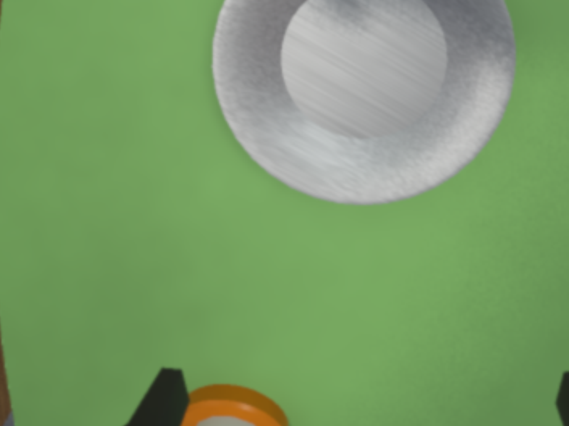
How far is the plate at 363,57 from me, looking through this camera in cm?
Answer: It's 29.6 centimeters away.
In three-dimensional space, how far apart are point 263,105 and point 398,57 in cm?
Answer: The distance is about 7.8 centimeters.
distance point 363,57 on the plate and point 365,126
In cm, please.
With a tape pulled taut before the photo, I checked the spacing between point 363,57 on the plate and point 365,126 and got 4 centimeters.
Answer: 4 centimeters, as you mentioned.
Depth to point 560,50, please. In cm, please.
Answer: The depth is 28.4 centimeters.
